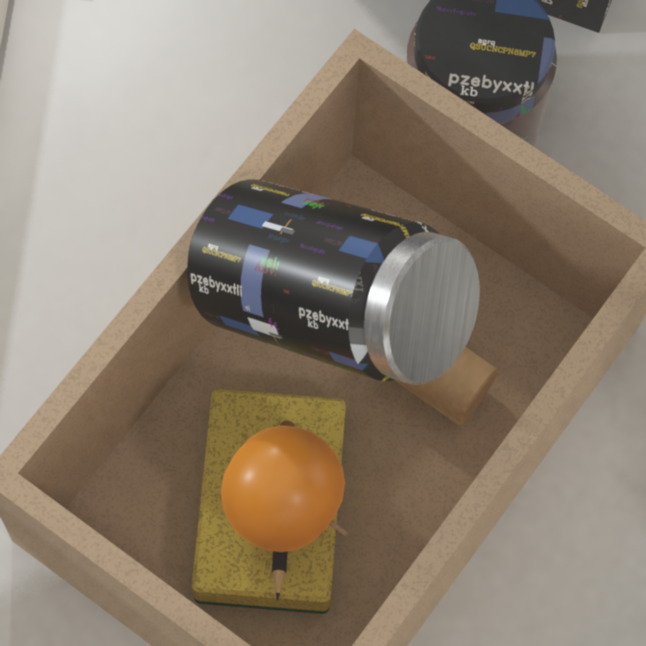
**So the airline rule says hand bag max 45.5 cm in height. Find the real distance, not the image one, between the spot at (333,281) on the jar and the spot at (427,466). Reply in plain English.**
About 19.4 cm.

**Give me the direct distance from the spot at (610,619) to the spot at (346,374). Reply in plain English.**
Around 19.2 cm.

